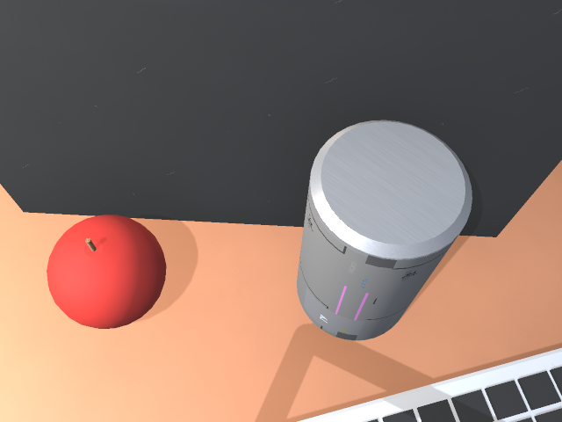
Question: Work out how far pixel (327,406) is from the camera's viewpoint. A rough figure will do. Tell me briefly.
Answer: Approximately 29 cm.

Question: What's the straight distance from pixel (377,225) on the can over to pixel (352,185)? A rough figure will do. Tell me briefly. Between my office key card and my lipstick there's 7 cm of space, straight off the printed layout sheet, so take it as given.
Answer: Around 2 cm, point to point.

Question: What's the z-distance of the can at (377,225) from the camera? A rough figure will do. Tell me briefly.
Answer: Close to 21 cm.

